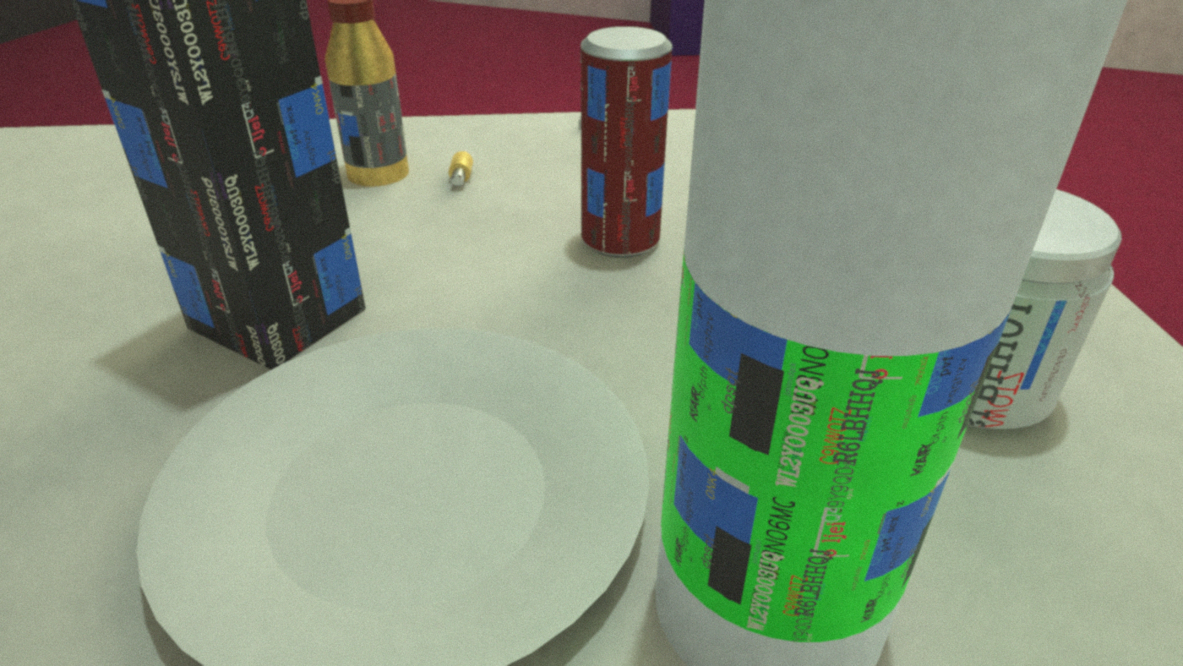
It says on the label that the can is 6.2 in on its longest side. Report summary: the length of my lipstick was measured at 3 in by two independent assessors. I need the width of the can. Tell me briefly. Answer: 2.3 in
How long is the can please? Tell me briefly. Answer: 6.2 in.
